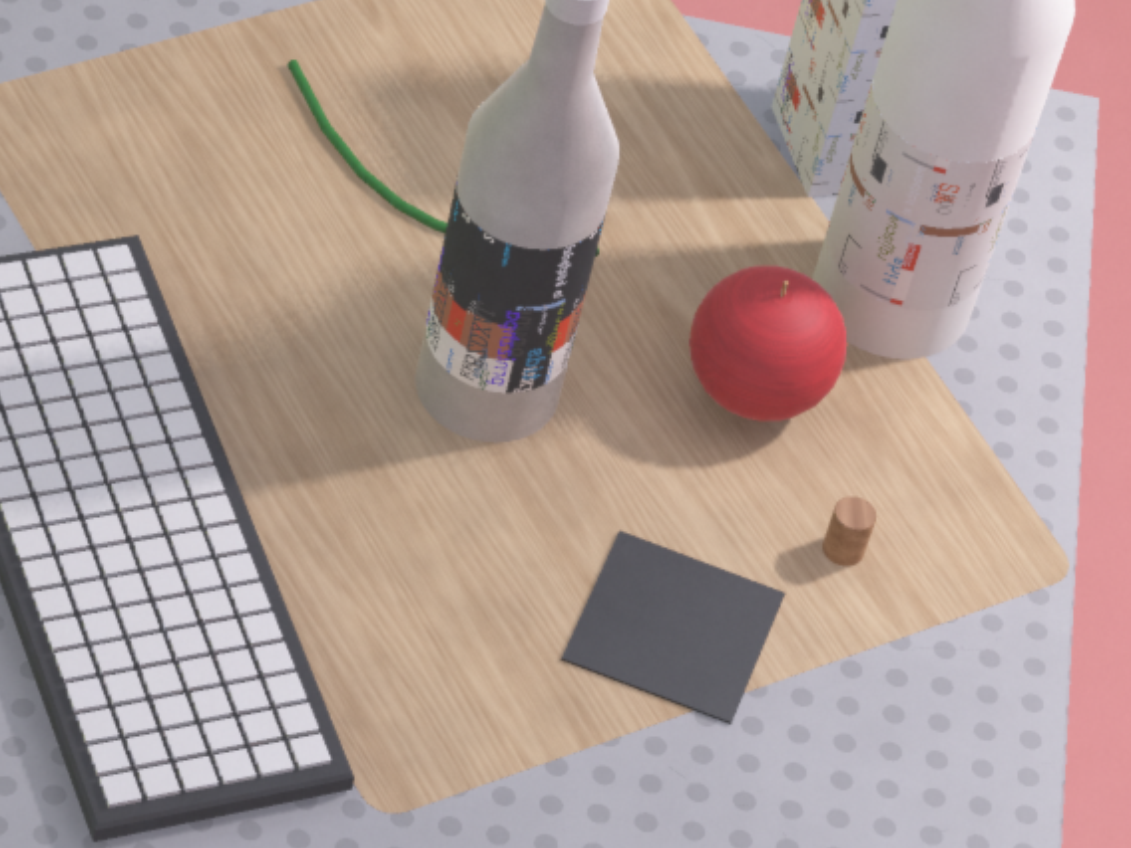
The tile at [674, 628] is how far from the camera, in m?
About 2.37 meters

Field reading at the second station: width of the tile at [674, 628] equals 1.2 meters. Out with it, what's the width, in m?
I think there's been a mix-up: it looks like 0.09 meters, not 1.2 meters.

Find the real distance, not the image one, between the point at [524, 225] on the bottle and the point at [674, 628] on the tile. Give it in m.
About 0.22 meters

